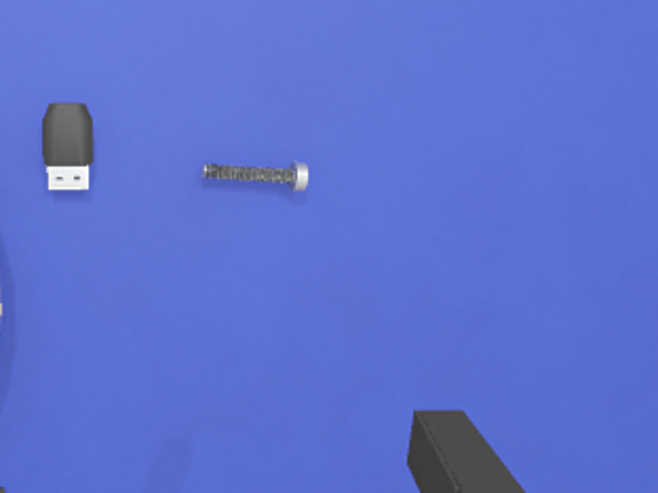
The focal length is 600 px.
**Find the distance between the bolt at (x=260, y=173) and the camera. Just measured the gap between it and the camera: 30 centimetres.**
That's 30 centimetres.

